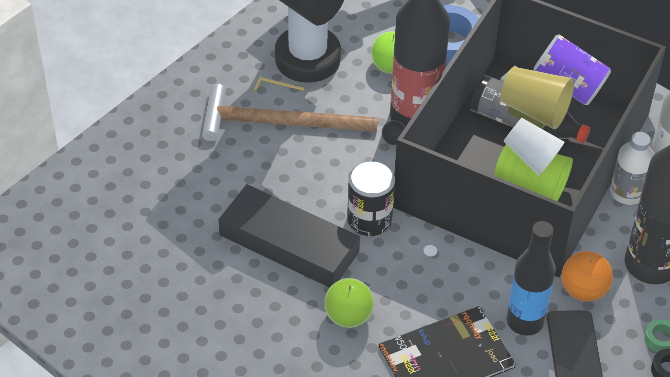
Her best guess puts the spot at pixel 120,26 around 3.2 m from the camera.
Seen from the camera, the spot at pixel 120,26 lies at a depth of 4.02 m.
